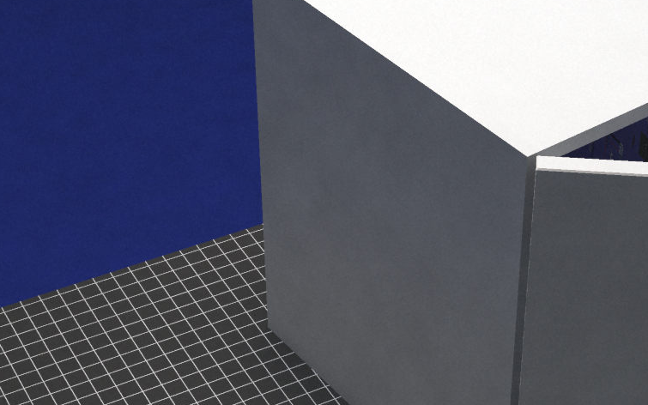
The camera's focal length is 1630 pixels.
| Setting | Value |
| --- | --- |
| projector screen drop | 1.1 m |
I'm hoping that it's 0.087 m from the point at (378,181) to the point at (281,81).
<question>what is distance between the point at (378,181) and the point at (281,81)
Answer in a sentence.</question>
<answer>The distance is about 0.116 m.</answer>
